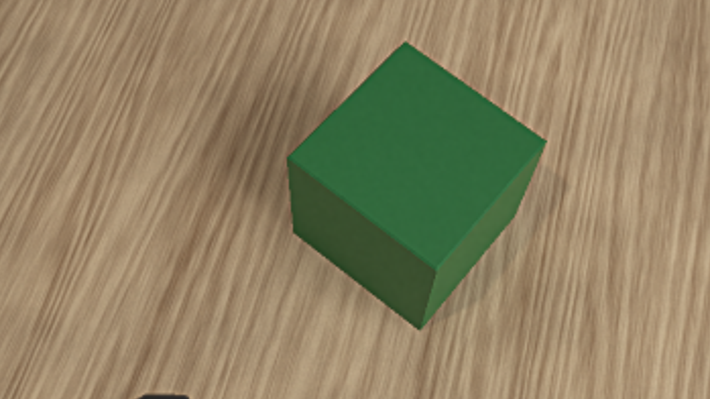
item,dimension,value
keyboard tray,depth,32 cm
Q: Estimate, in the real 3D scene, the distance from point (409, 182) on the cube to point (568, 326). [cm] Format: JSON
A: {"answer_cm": 8.6}
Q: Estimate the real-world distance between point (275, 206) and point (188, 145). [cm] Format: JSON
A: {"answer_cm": 4}
